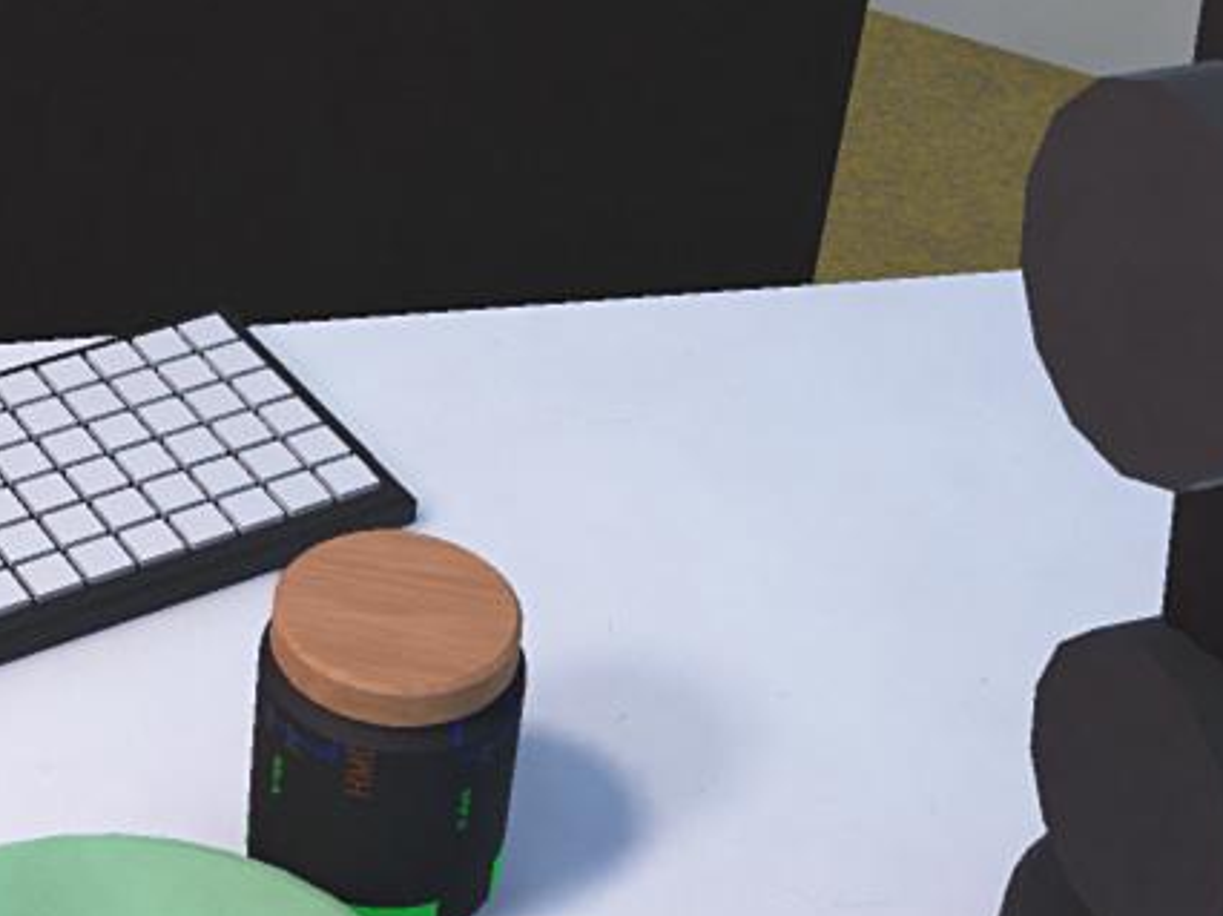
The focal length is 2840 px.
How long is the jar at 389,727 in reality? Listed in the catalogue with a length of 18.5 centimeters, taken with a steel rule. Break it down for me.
True size: about 18.5 cm (as stated)
There's nothing to calculate: the length is 18.5 cm.
